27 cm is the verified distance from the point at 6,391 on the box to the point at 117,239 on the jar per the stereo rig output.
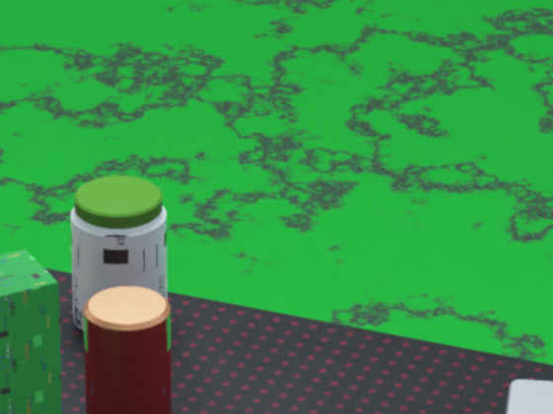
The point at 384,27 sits 482 cm from the camera.
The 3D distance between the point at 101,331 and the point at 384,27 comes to 206 cm.
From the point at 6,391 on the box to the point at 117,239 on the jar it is 27 cm.
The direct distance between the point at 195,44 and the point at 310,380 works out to 189 cm.
